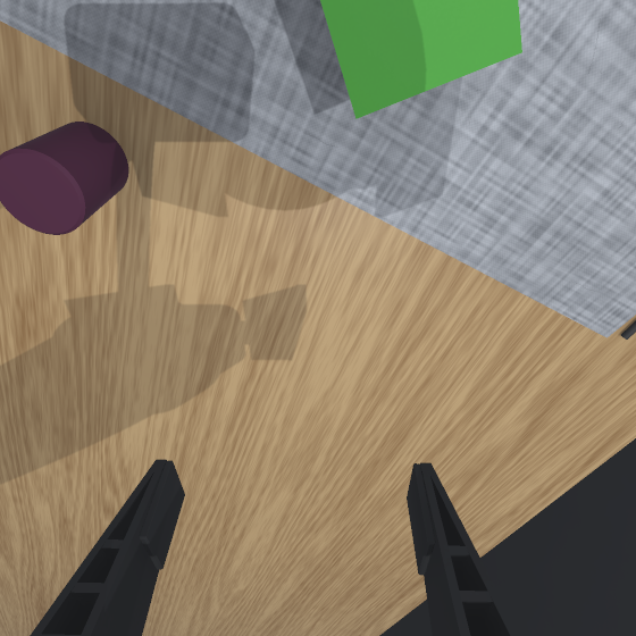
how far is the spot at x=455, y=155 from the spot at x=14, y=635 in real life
It comes to 0.868 metres.
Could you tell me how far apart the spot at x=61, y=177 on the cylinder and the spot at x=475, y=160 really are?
I'd say 0.175 metres.
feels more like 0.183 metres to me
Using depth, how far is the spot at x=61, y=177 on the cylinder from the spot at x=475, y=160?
About 0.175 metres apart.
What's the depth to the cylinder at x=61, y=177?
Looks like 0.158 metres.
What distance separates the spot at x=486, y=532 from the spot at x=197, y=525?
Around 0.281 metres.
